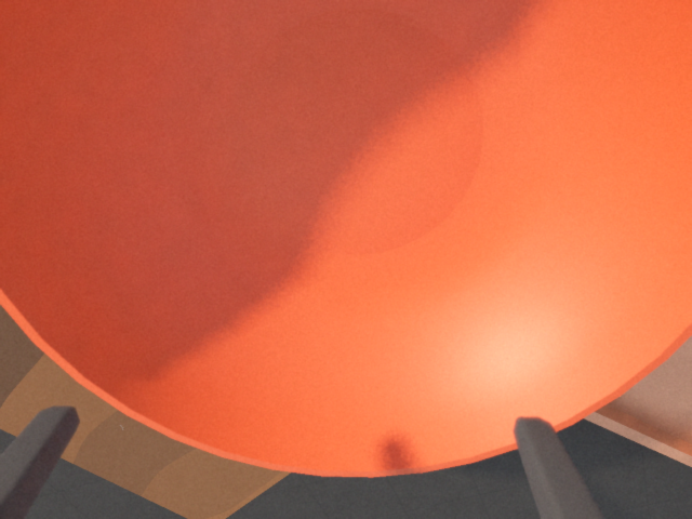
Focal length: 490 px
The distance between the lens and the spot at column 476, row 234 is 17.3 cm.
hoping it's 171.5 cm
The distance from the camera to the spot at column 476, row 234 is 17.3 cm.
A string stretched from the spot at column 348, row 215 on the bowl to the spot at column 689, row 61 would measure 10.2 cm.
